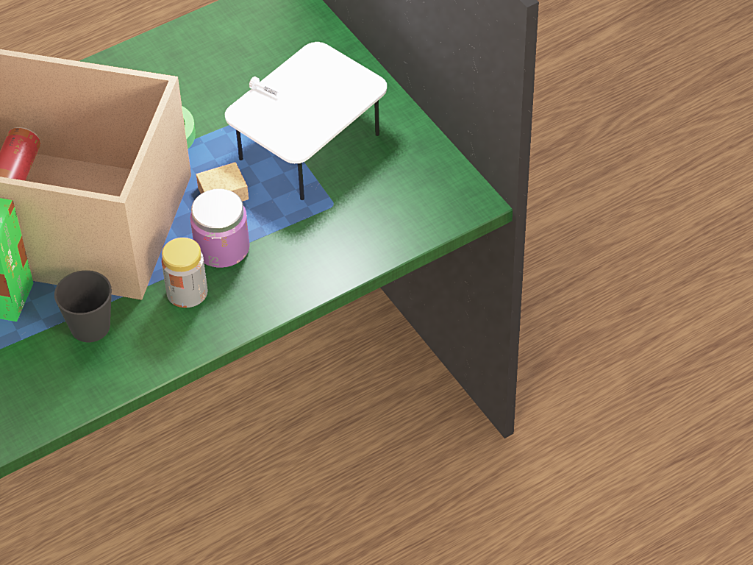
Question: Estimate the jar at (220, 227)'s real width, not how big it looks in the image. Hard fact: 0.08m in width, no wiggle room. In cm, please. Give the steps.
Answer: True span: about 8.0 cm, as given
Answer: 8.0 cm
